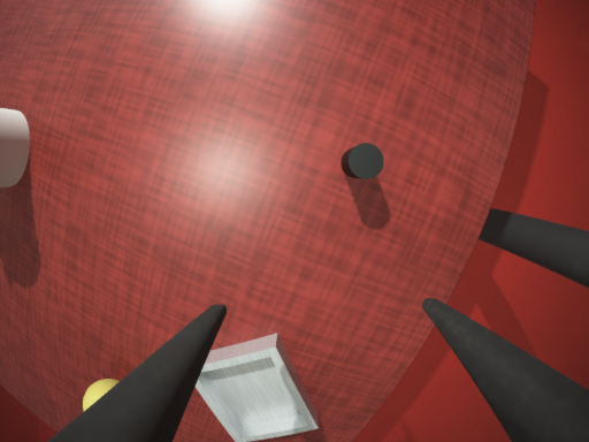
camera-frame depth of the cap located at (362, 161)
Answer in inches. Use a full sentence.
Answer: Relative to the camera, the cap located at (362, 161) sits at a depth of 5.9 inches.
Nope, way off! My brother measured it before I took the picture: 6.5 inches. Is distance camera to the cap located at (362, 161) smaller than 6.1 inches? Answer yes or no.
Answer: no
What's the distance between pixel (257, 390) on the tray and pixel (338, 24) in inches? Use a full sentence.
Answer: The direct distance between pixel (257, 390) on the tray and pixel (338, 24) works out to 12 inches.
